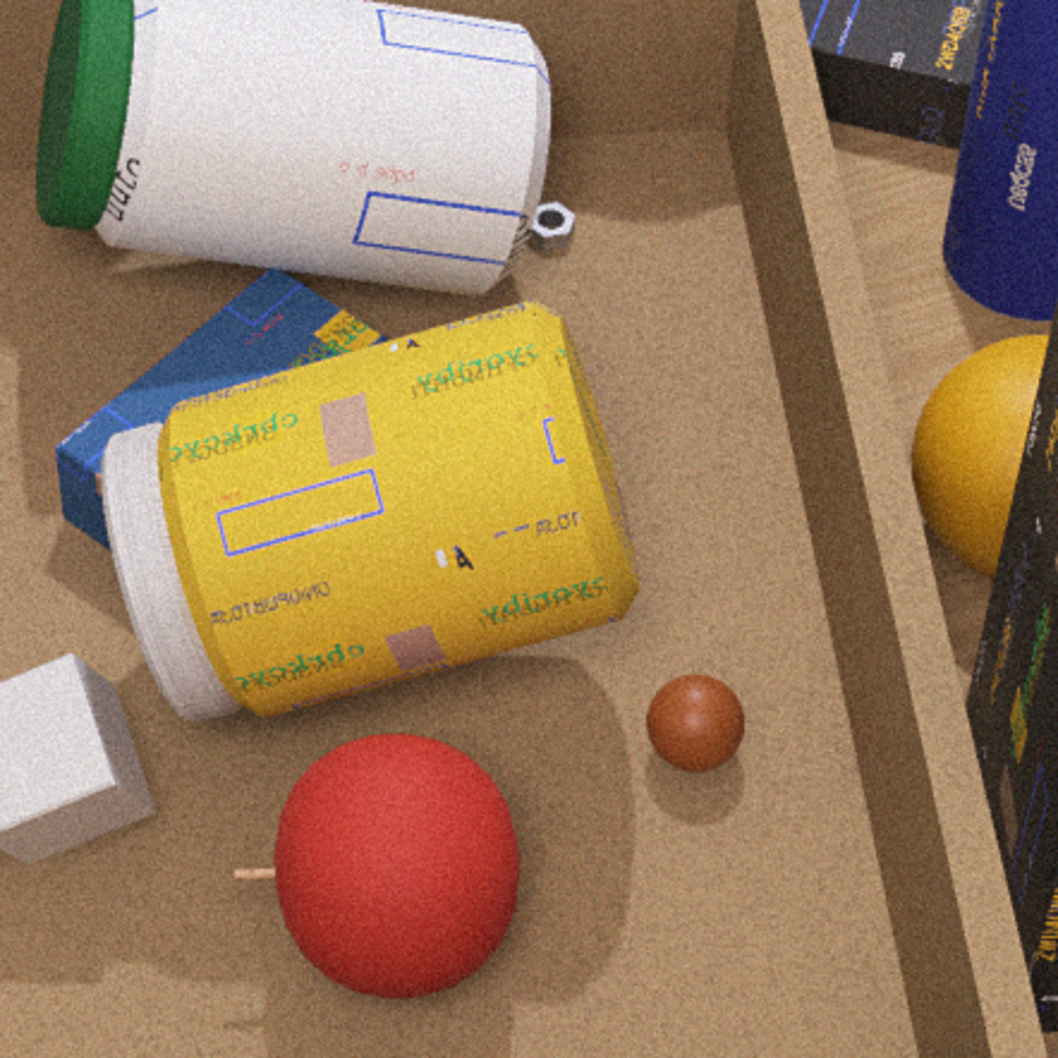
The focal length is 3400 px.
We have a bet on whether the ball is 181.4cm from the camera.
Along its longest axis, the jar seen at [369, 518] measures 12.6cm.
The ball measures 2.5cm across.
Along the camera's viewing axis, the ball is 87.7cm out.
